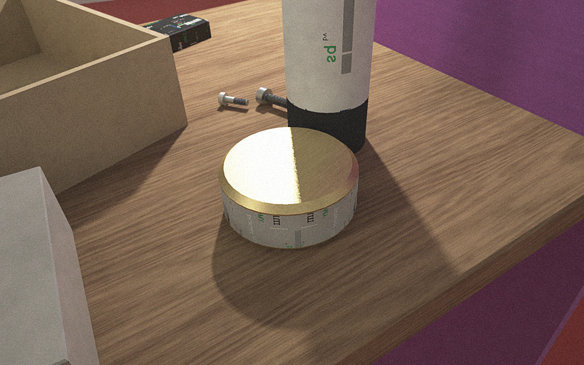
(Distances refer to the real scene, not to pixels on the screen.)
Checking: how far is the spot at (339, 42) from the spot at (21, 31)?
about 38.9 cm

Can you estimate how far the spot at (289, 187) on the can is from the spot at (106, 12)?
about 287.9 cm

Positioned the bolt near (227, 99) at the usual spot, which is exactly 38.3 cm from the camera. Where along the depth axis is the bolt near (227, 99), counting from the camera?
38.3 cm

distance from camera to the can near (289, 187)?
about 24.2 cm

